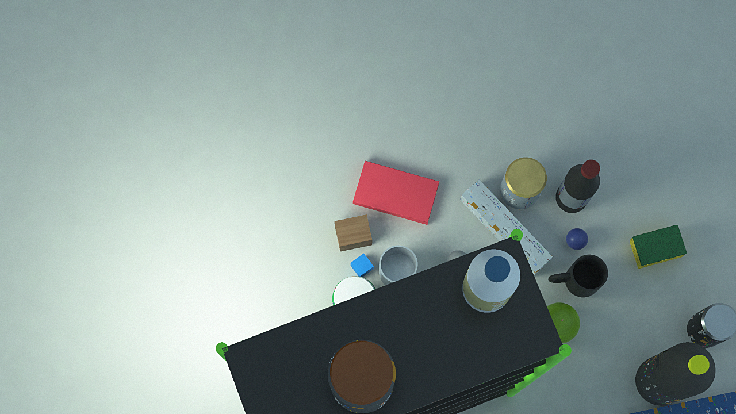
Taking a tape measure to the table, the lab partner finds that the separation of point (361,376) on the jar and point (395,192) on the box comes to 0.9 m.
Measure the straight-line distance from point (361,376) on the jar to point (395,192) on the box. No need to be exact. 0.9 m
